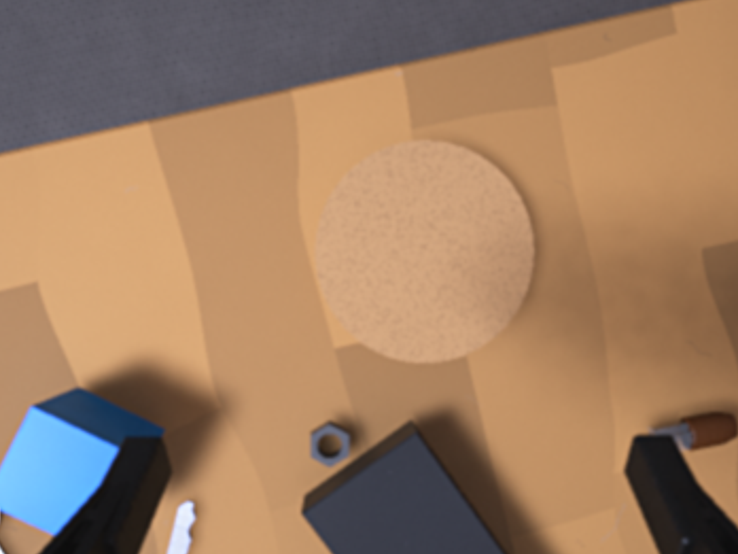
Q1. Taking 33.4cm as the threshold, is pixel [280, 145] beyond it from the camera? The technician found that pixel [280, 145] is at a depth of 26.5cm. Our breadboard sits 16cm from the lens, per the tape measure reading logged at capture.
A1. no

